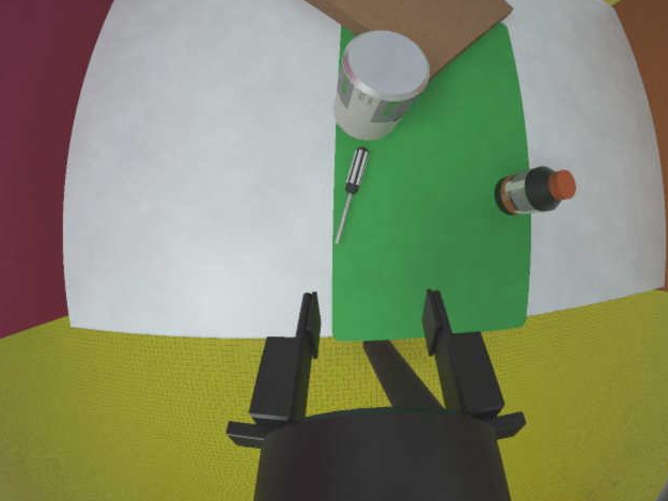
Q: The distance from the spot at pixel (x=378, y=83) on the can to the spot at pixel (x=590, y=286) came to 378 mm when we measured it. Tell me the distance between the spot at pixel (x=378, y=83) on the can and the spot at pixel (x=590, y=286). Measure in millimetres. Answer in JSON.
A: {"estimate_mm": 378}
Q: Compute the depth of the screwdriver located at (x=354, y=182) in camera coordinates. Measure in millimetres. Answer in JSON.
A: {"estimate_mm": 268}
